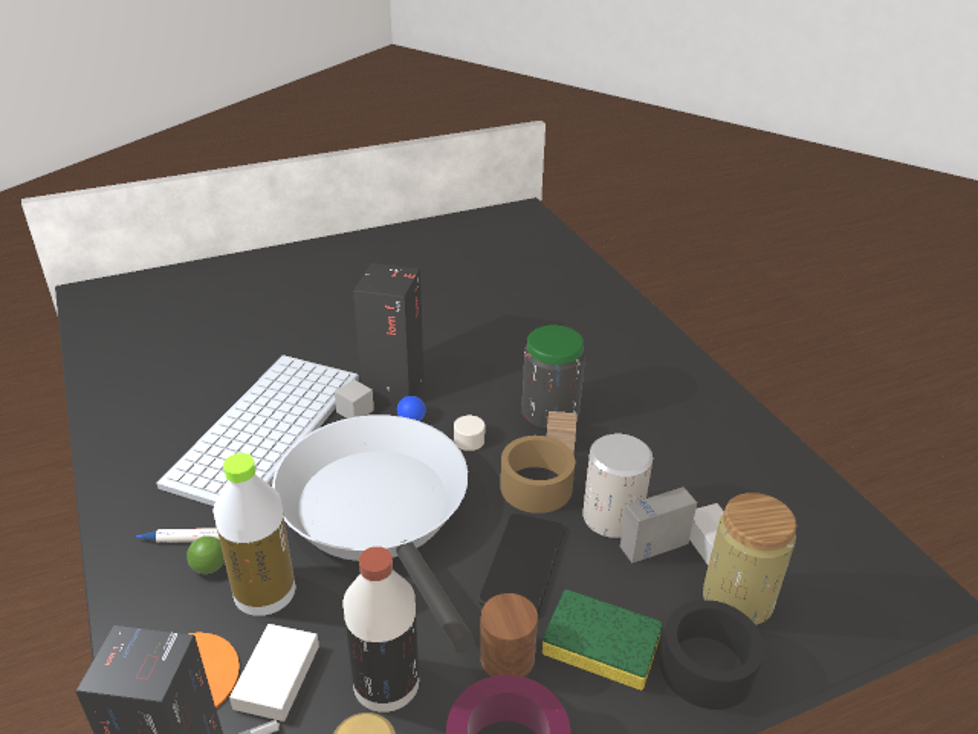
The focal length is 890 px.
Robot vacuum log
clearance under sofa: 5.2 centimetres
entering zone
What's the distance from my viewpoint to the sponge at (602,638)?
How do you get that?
Actual span ≈ 11.1 cm
Edge pixels: (550, 621), (653, 656)
Apparent span = √((653 − 550)² + (656 − 621)²) = 109 px
Distance from the camera = focal length × actual span / apparent span = 890 × 11.1 / 109 = 90.6 cm
